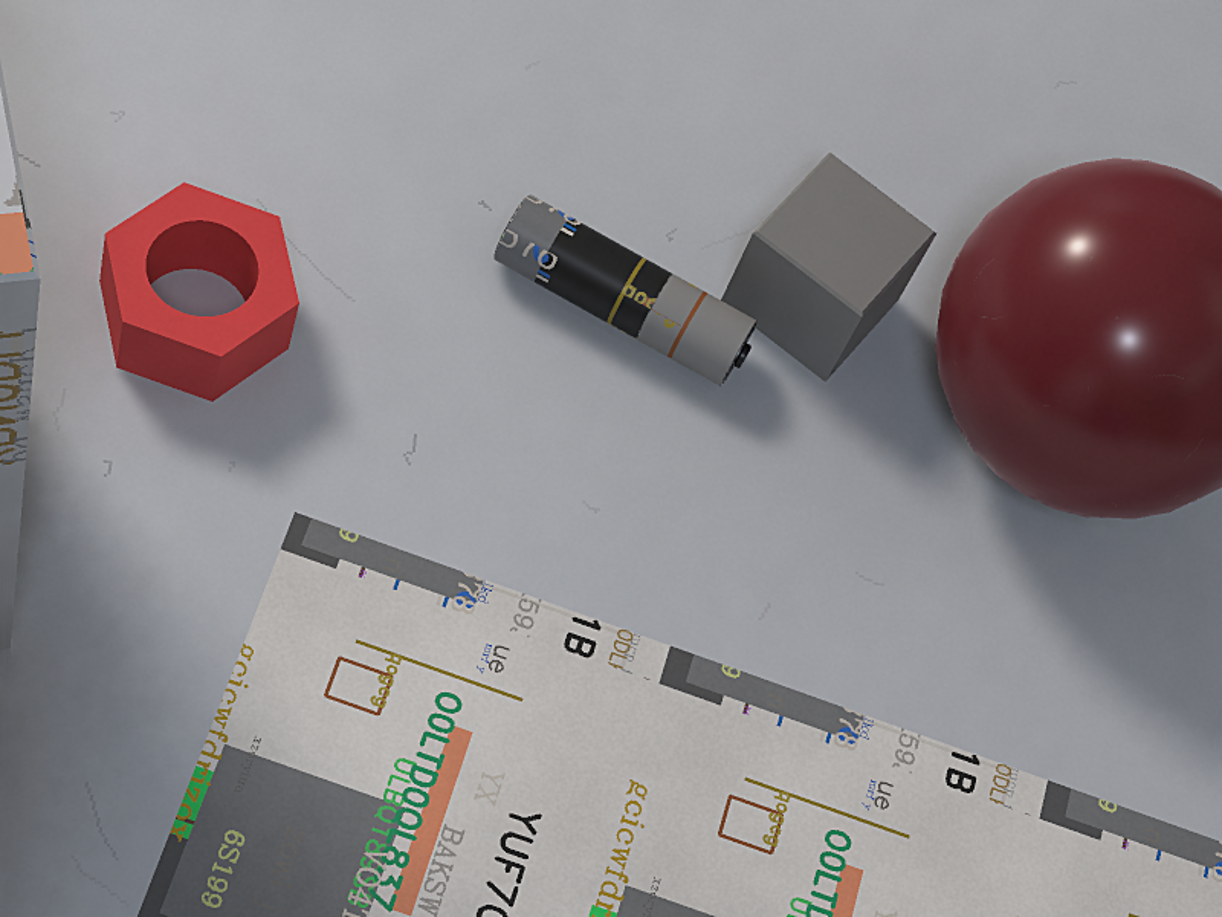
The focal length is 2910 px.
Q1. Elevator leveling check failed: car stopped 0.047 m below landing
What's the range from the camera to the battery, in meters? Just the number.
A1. 0.546

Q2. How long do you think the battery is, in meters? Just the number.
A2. 0.051

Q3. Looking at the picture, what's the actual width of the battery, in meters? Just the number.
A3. 0.014

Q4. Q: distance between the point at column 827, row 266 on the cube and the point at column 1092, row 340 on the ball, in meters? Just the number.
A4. 0.058

